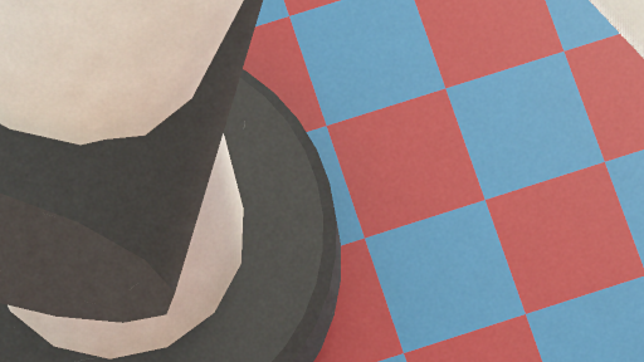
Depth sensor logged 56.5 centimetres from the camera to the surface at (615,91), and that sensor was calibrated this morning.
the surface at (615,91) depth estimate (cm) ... 56.5
